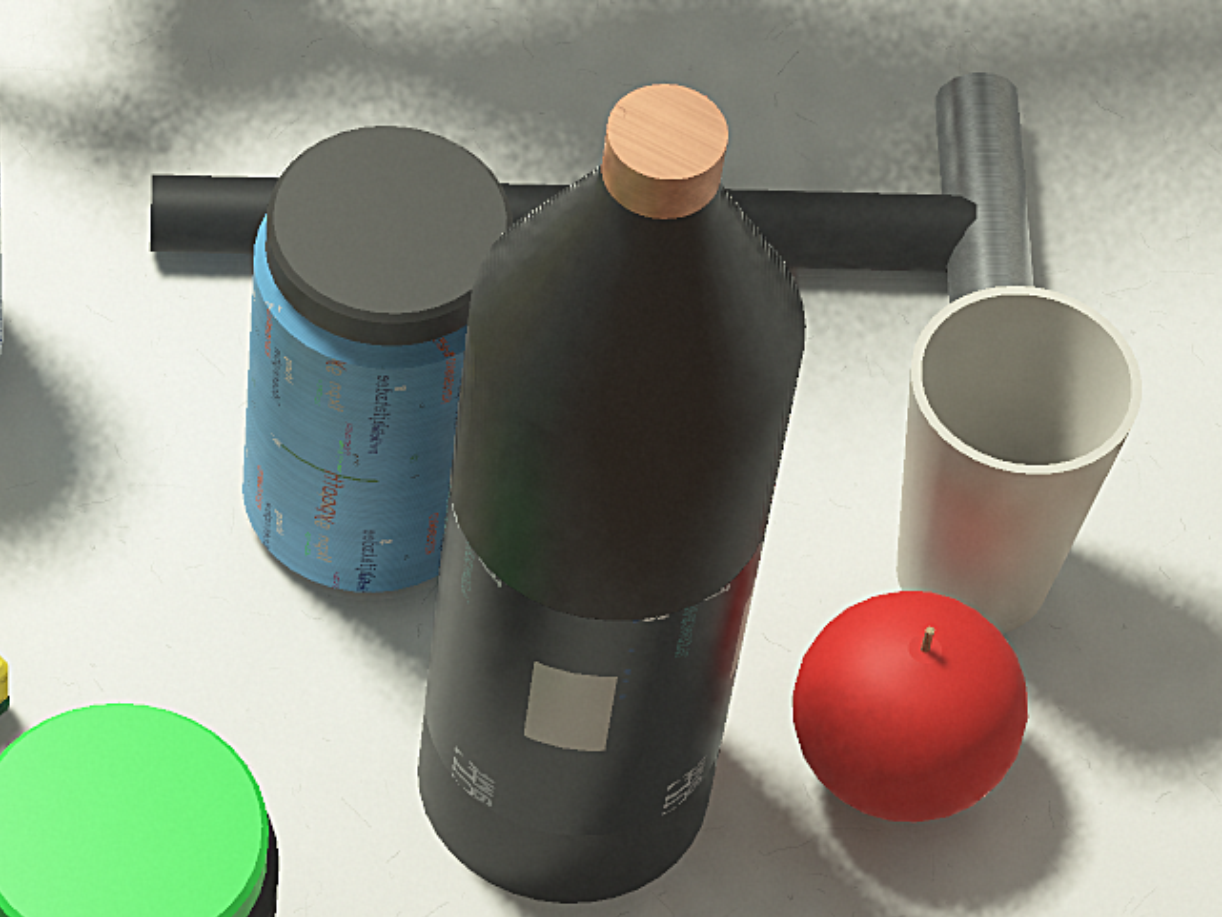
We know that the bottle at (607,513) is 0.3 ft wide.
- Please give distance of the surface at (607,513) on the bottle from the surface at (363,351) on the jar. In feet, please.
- I get 0.5 ft.
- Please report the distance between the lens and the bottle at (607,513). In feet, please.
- 4.6 ft.
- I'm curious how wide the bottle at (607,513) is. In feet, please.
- That's given as 0.3 ft.
